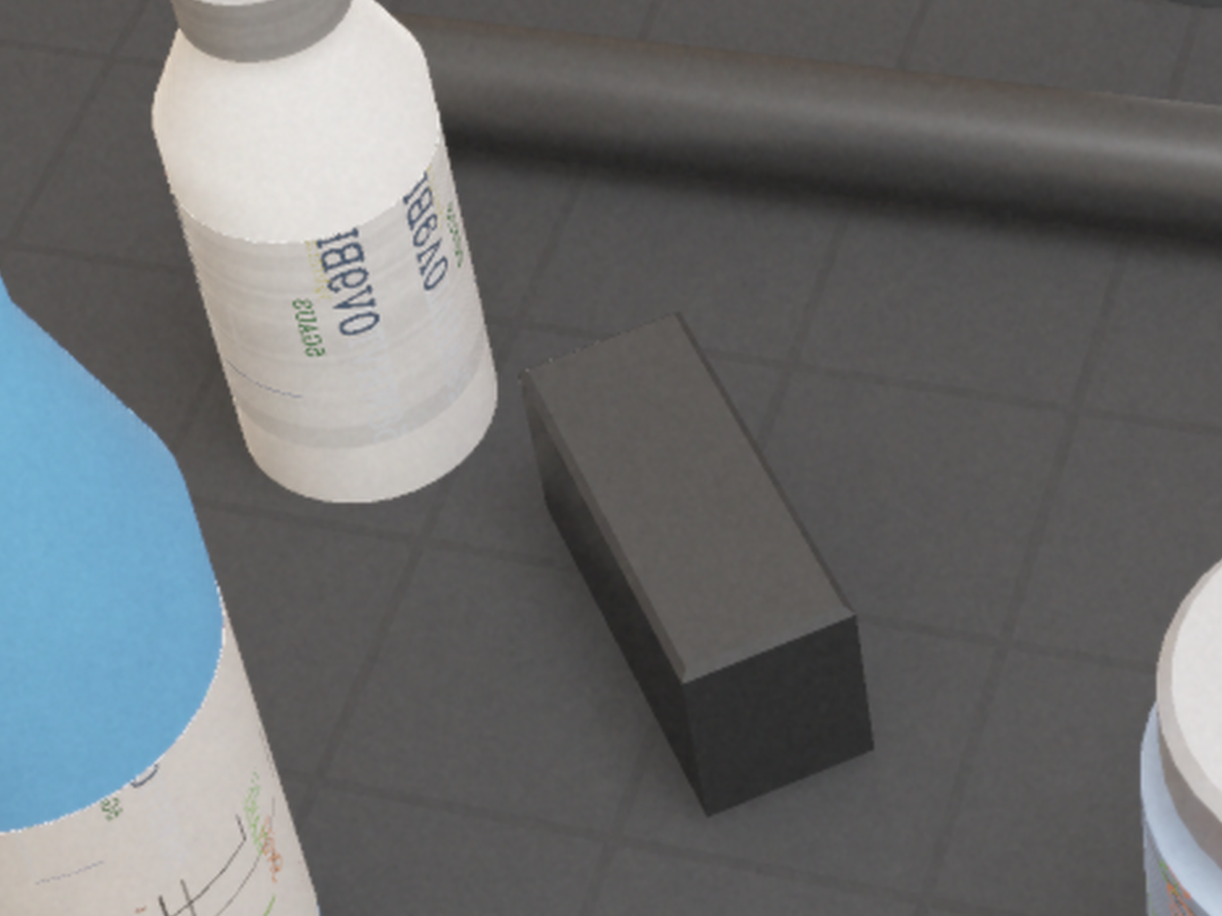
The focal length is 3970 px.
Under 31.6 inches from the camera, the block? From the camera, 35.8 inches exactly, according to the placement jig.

No.

